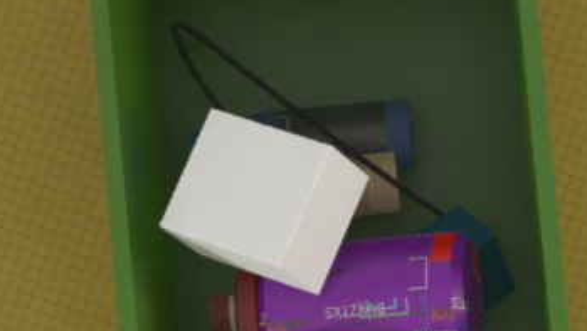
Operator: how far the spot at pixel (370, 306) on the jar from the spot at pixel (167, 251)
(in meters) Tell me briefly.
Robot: Close to 0.2 m.
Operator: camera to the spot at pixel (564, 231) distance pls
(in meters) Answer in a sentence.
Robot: Its depth is about 1.9 m.
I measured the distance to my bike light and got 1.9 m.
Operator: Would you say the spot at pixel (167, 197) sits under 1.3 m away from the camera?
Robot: no
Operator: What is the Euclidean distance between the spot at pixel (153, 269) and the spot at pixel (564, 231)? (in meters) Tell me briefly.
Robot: Roughly 0.3 m in a straight line.
